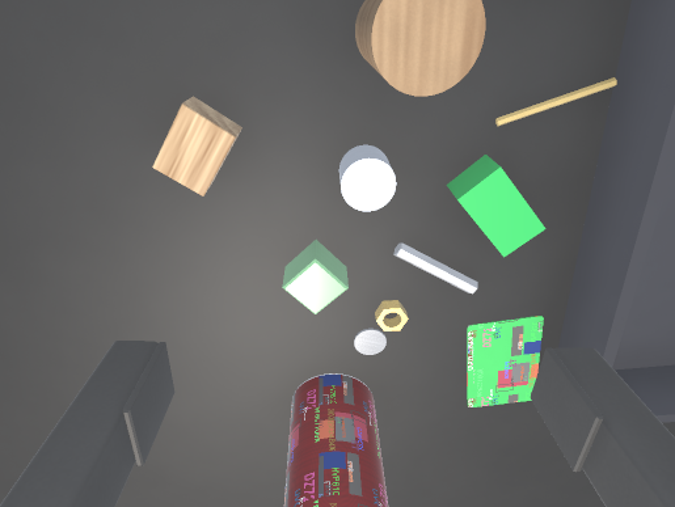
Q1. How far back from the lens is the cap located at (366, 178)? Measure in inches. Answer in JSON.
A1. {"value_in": 9.3}

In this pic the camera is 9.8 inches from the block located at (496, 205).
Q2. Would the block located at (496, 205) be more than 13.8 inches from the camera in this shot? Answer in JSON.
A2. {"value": false}

